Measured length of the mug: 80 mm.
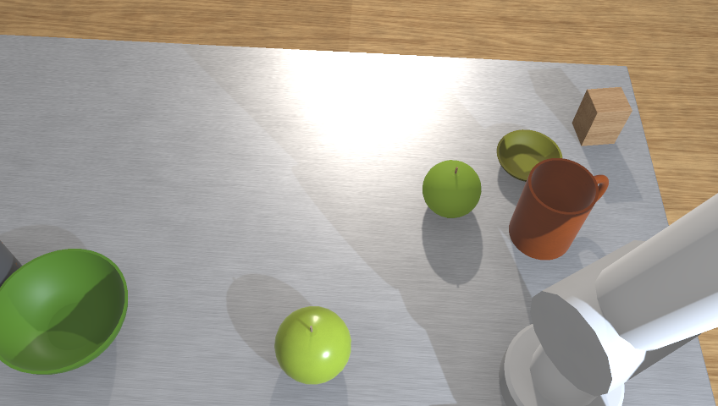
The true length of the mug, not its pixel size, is 80 mm.
